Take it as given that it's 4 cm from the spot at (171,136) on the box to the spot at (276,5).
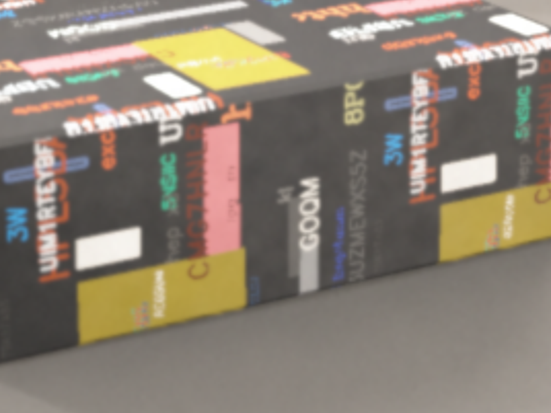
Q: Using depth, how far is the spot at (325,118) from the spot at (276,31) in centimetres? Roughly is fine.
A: I get 2 cm.
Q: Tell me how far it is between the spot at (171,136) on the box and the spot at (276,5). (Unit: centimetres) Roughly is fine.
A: 4 cm
